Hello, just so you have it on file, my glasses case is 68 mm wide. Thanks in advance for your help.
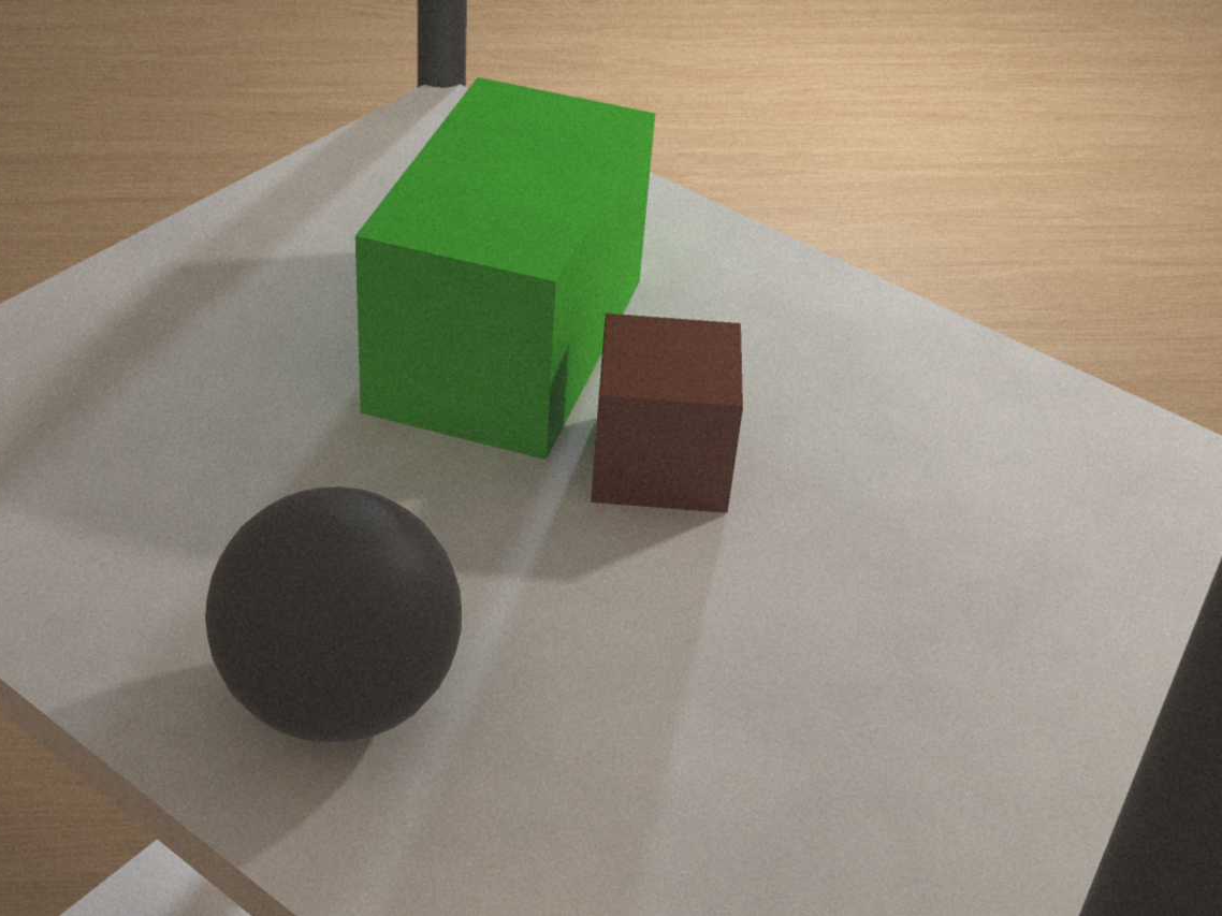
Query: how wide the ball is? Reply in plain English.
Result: The physical width of the ball comes out to 55 mm.
